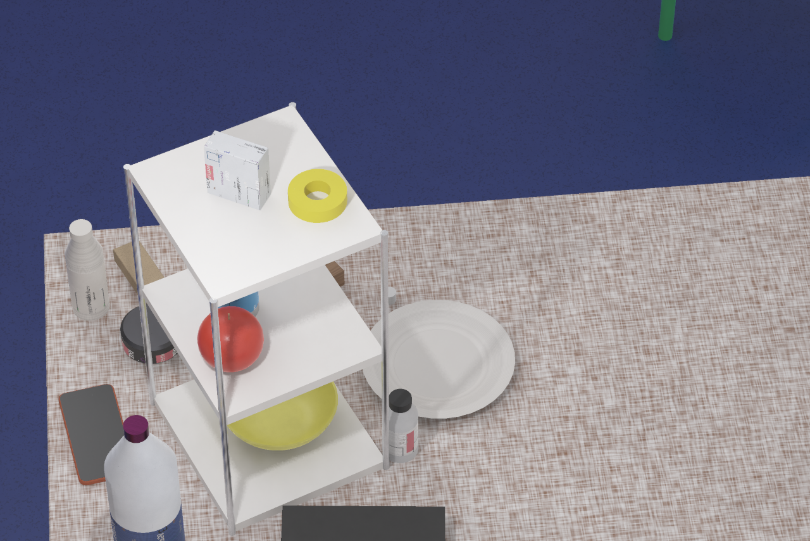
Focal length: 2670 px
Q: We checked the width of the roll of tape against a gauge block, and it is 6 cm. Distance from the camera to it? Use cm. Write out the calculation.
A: Physical size = 6.0 cm (from the question)
Edges: (288, 195), (347, 195)
Size in the image = 347 - 288 = 59 px
Distance = focal length * physical size / size in the image = 2670 * 6.0 / 59 = 271.5 cm
